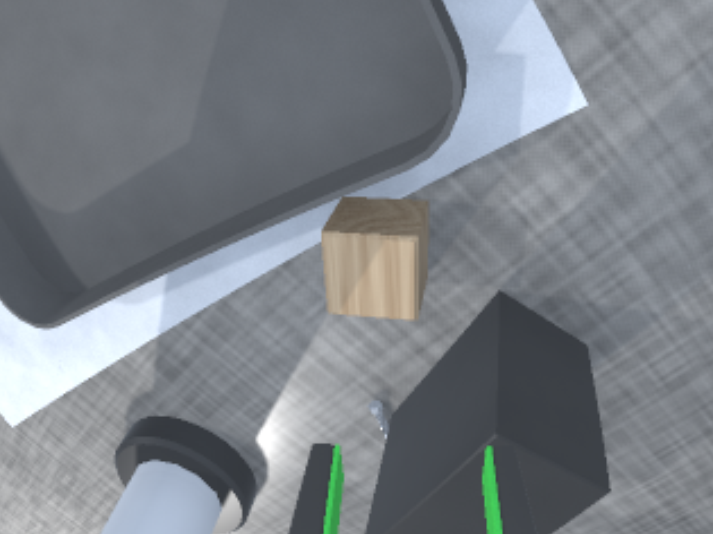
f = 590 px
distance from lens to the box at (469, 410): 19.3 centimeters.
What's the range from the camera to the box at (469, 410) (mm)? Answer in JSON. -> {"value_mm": 193}
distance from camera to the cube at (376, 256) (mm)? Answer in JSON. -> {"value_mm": 200}
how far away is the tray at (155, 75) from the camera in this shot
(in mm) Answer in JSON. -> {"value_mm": 217}
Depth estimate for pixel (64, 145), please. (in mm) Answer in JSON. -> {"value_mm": 242}
